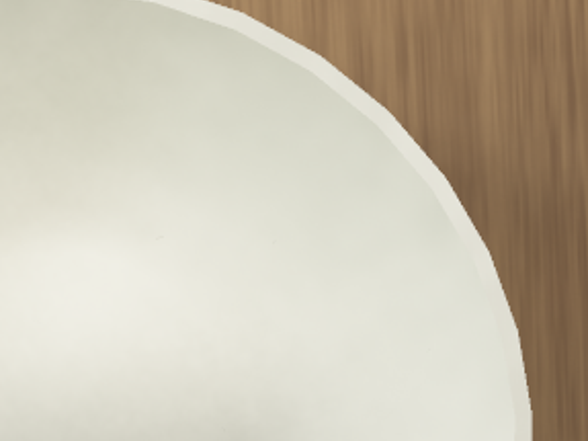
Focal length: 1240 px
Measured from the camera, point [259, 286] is 24.4 cm away.
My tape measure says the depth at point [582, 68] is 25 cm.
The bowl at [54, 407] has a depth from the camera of 23.8 cm.
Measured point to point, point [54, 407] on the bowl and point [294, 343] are 4.8 cm apart.
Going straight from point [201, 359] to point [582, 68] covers 9.3 cm.
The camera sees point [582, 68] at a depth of 25 cm.
